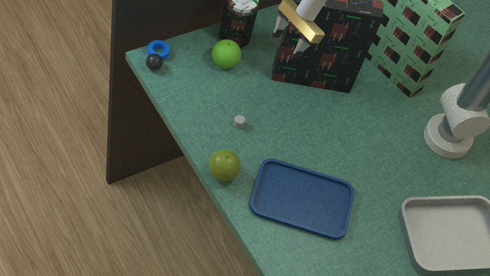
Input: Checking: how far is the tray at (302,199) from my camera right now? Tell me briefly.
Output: Close to 1.8 m.
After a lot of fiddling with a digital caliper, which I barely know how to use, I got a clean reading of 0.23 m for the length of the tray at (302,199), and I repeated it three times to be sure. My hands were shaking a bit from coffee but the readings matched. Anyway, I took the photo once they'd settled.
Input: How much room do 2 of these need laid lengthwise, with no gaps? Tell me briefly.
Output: Going by the figure you gave, it's 0.46 m.
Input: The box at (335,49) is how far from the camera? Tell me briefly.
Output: 1.86 m.
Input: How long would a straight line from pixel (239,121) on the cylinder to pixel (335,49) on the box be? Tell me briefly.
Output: It comes to 0.29 m.
